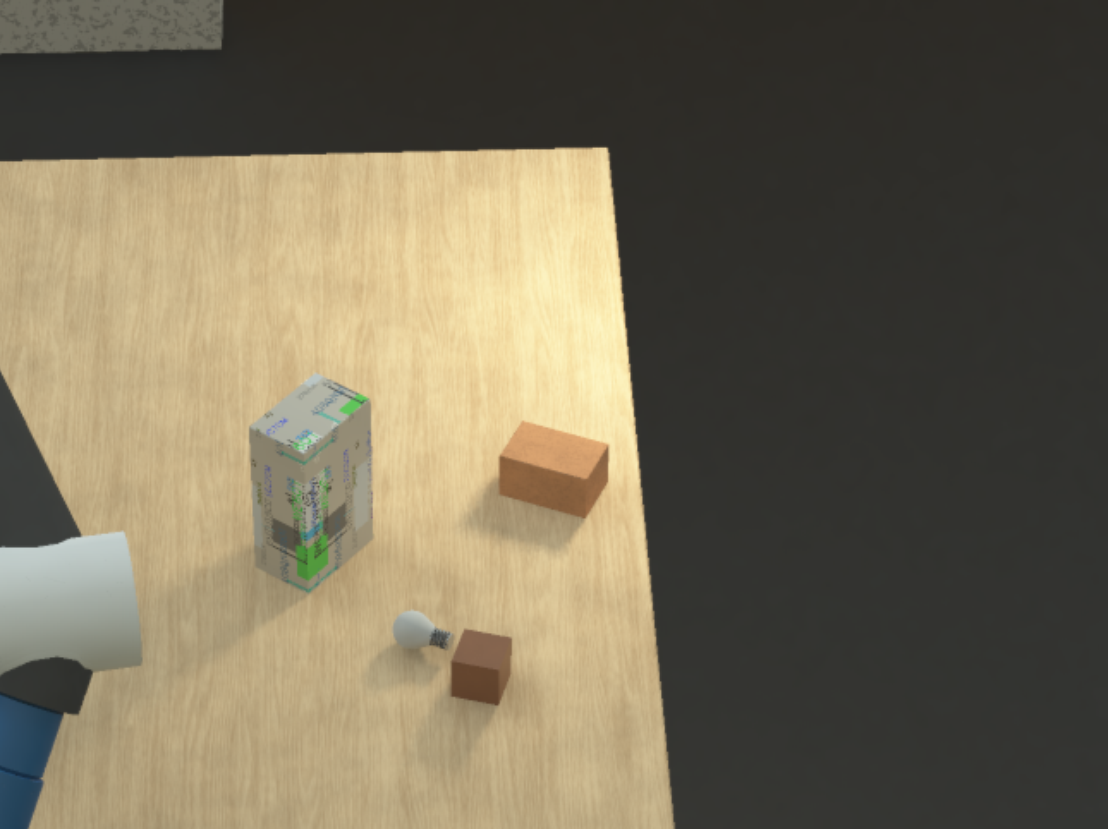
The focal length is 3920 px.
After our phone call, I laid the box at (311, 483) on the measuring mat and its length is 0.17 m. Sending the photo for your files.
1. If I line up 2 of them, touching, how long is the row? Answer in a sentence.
Going by the figure you gave, it's 0.34 m.
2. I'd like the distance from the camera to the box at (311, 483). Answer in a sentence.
That's 3.07 m.
